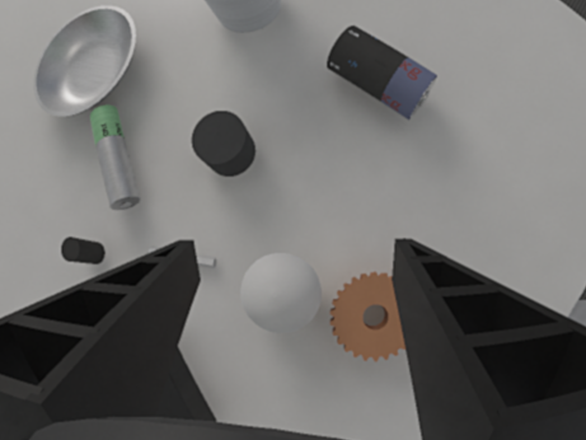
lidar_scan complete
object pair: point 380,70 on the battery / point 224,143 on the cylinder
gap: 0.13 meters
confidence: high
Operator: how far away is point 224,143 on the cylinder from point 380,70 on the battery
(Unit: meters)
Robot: 0.13
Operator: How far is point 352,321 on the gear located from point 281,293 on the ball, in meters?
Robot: 0.06
